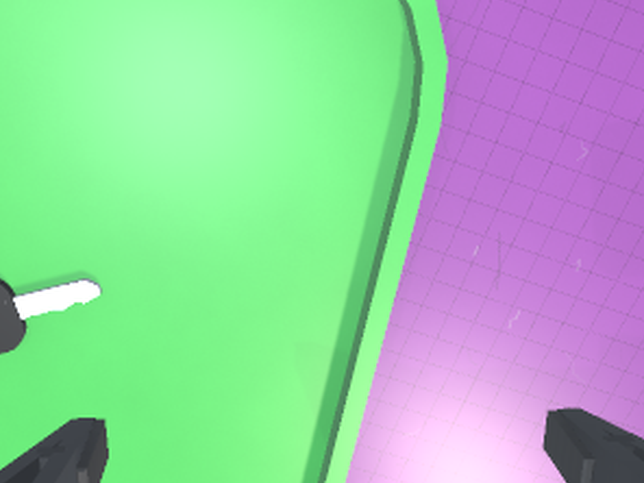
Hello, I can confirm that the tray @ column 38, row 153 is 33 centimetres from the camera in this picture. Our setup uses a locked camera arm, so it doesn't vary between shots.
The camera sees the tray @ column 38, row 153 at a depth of 33 centimetres.
